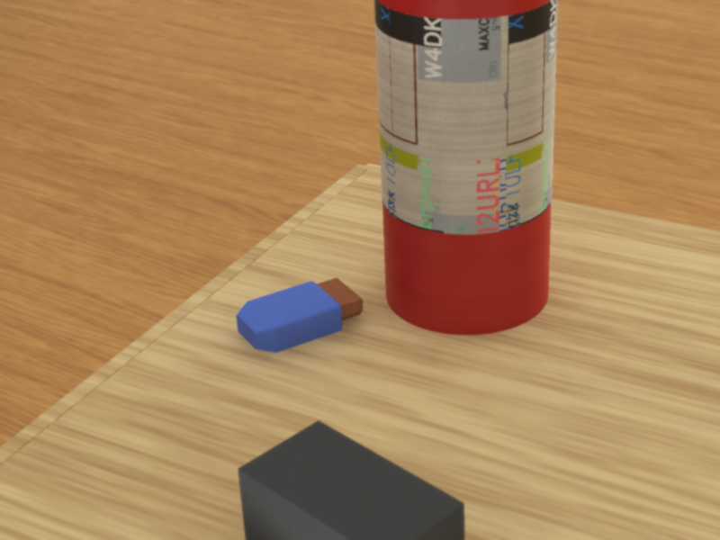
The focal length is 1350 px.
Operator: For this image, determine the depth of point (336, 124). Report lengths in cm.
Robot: 349.4 cm.
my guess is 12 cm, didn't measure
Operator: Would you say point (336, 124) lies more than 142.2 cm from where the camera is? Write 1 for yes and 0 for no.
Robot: 1
